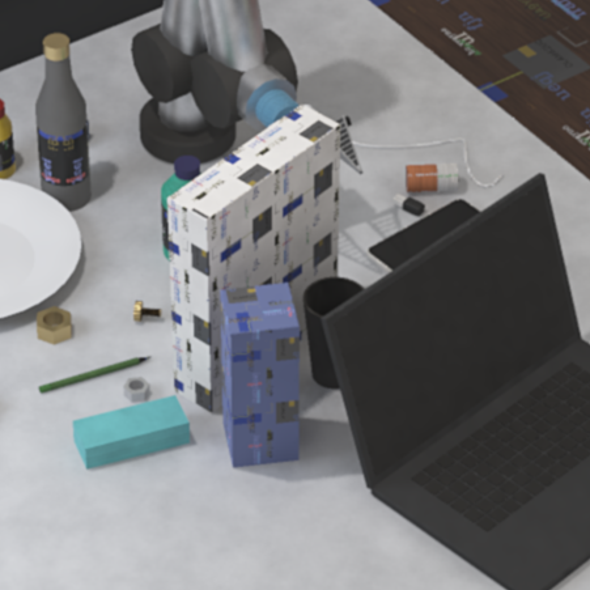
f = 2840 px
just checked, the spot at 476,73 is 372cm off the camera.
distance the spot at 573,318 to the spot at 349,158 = 25cm
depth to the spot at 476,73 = 372cm
